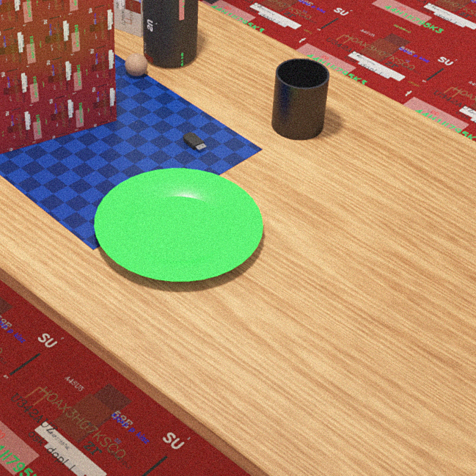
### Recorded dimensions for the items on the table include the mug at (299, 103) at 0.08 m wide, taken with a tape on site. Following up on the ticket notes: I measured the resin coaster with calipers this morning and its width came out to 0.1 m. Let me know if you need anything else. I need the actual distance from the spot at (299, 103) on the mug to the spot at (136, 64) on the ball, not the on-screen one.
I get 0.3 m.

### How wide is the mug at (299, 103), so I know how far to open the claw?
Using the given value, 0.08 m.

